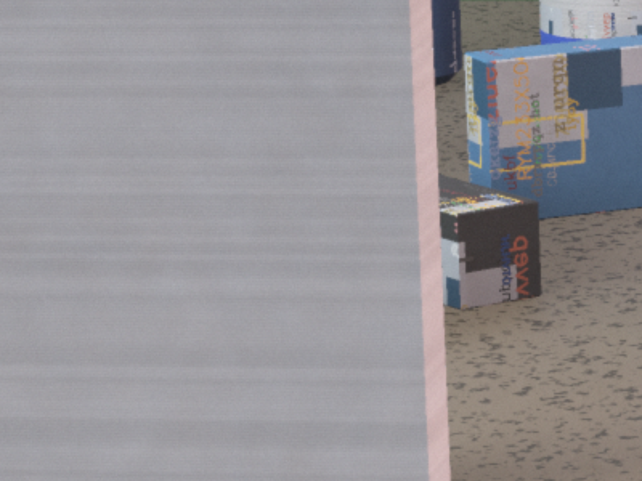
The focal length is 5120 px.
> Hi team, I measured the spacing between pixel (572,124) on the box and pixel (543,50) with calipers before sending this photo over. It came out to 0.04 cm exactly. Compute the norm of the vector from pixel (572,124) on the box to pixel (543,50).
I think there's been a mix-up: it looks like 0.04 m, not 0.04 cm.
